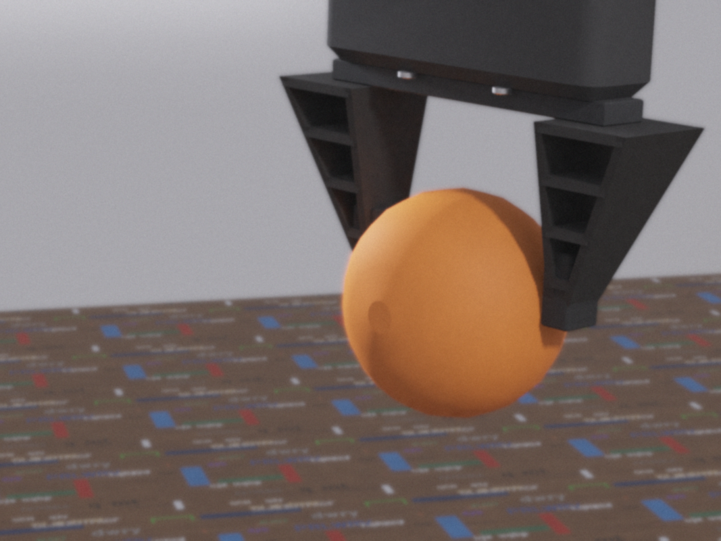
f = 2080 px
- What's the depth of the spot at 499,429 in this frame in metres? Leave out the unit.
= 3.859
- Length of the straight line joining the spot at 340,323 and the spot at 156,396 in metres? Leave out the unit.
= 0.707
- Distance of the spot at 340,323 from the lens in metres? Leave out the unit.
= 4.663
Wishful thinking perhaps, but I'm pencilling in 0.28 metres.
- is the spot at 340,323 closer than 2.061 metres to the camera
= Nope.
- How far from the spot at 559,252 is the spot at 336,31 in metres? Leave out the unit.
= 0.091
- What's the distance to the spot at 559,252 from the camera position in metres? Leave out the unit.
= 0.524
